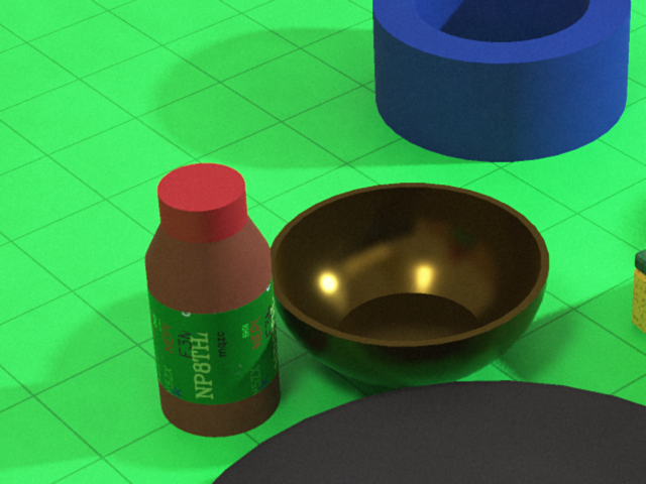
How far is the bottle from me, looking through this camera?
It's roughly 0.709 m from the lens.
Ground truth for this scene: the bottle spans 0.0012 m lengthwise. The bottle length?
I think there's been a mix-up: it looks like 0.099 m, not 0.0012 m.
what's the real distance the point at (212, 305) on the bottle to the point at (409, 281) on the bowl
About 0.118 m, straight-line.
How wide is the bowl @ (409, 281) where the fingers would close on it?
0.099 m or so.
